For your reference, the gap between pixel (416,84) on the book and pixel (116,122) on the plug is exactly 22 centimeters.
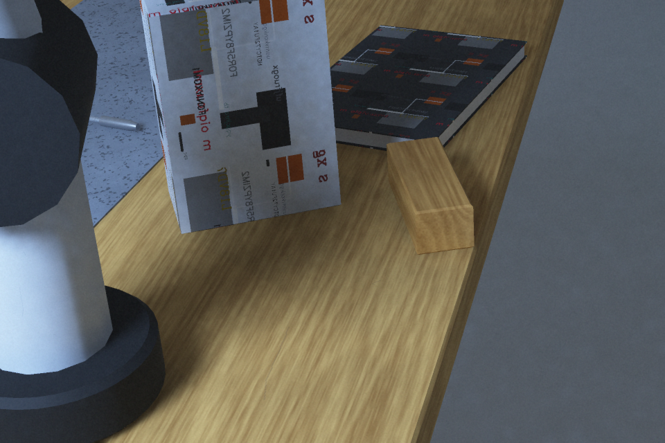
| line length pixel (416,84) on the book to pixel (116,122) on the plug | 22 centimeters |
